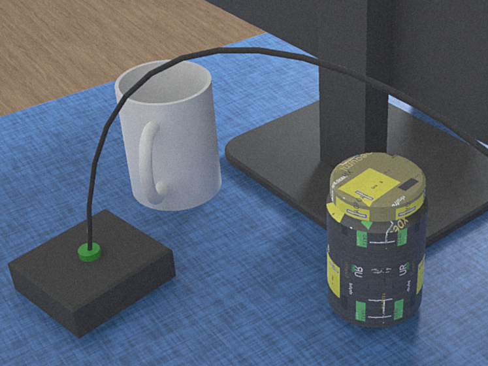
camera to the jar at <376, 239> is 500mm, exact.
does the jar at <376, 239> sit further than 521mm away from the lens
no
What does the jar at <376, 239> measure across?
58mm wide.
